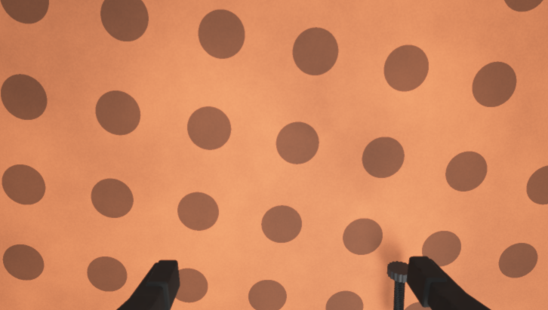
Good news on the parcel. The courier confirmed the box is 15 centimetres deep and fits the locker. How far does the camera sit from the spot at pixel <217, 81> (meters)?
0.137 m

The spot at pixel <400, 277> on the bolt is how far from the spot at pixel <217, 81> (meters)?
0.124 m

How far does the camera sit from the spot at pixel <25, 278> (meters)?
0.155 m

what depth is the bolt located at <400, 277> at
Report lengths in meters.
0.149 m

